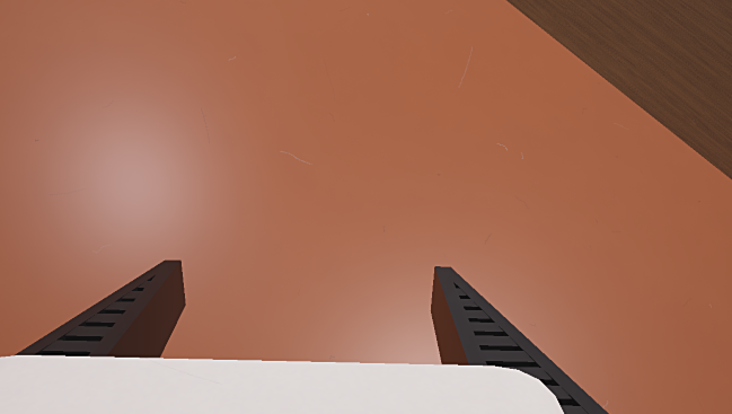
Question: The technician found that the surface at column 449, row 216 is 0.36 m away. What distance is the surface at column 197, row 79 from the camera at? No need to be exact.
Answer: 0.36 m

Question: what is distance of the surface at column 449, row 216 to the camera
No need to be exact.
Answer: 0.36 m

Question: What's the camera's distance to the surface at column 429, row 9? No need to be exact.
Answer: 0.45 m

